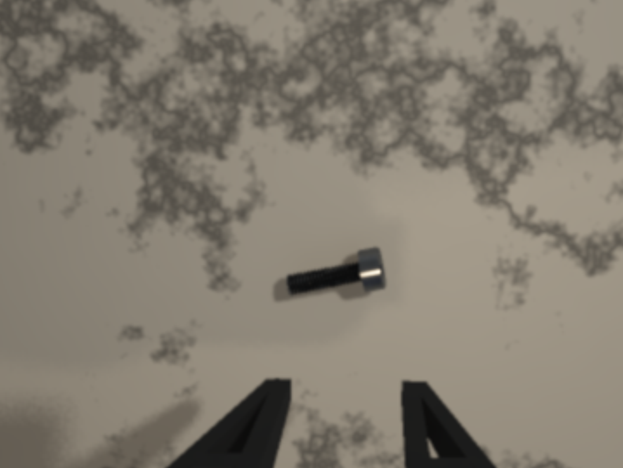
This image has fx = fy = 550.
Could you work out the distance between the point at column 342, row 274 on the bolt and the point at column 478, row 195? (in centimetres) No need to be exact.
Just about 4 cm.

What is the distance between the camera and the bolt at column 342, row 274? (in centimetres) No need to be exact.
15 cm or so.

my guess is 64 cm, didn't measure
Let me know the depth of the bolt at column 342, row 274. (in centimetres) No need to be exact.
Roughly 15 cm from the viewpoint.

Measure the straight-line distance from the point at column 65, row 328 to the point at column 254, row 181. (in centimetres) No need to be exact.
My estimate is 7 cm.

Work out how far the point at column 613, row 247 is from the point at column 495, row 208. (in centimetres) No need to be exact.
About 4 cm, straight-line.

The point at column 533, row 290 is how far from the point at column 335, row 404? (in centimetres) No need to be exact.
Looks like 7 cm.

